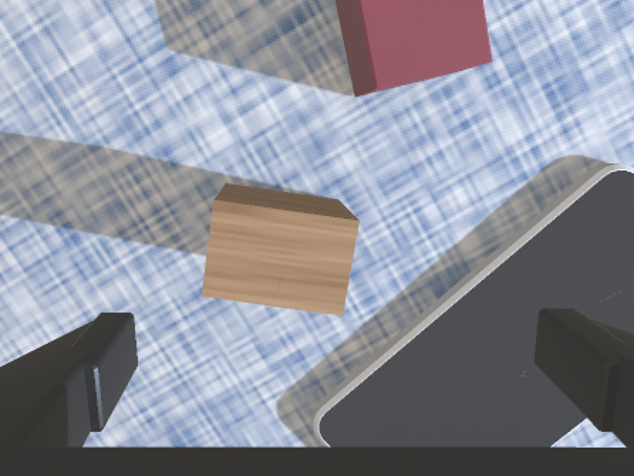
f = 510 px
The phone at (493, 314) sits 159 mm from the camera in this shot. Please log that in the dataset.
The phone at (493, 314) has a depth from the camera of 159 mm.
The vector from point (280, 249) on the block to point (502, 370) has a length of 87 mm.
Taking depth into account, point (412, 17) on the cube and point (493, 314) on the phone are 90 mm apart.
